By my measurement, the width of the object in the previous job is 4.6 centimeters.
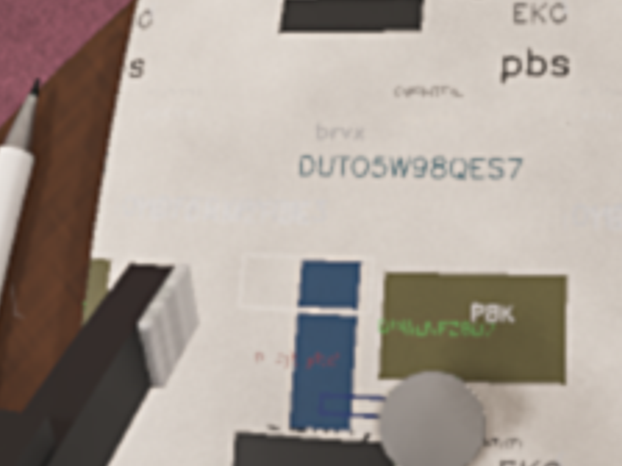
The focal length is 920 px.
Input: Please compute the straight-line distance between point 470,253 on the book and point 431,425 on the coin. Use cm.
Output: Roughly 3.9 centimeters in a straight line.
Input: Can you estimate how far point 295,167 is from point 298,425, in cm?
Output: The distance is about 5.9 centimeters.
